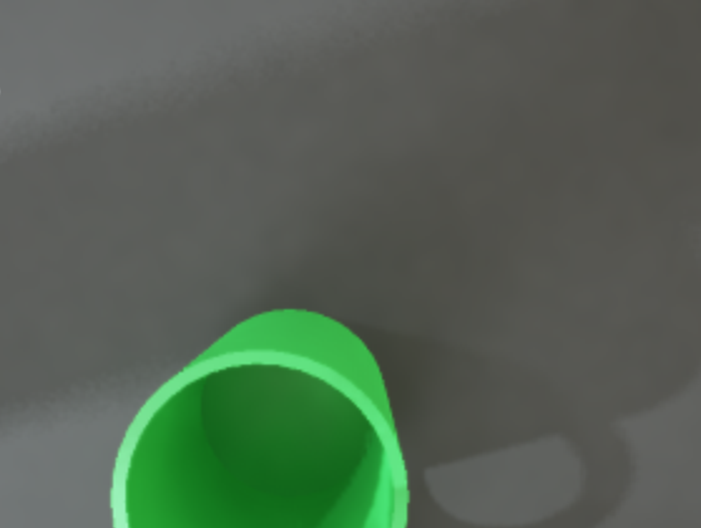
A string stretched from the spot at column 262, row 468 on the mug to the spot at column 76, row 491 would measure 6.7 cm.
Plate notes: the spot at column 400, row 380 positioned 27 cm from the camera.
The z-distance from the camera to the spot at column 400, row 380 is 27 cm.
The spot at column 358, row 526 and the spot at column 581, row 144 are 15.9 cm apart.
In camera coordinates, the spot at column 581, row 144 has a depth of 26.7 cm.
